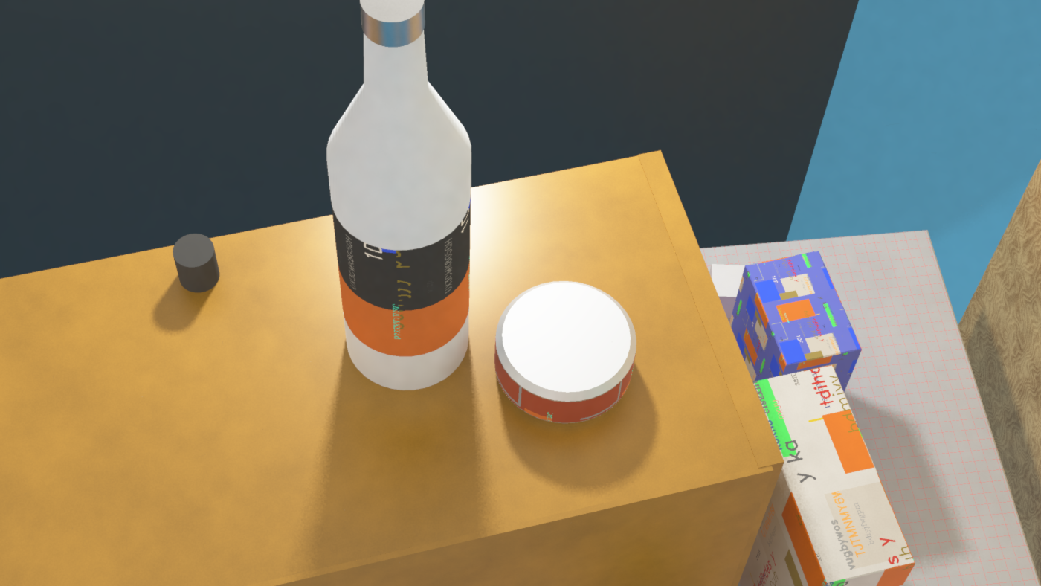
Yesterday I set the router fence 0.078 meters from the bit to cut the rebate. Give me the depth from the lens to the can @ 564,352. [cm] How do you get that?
Physical size ≈ 8.3 cm
Edges: (495, 345), (633, 359)
Size in the image = √((633 − 495)² + (359 − 345)²) = 139 px
Focal length ≈ 1600 px
Depth = focal length × physical size / size in the image = 1600 × 8.3 / 139 = 95.5 cm
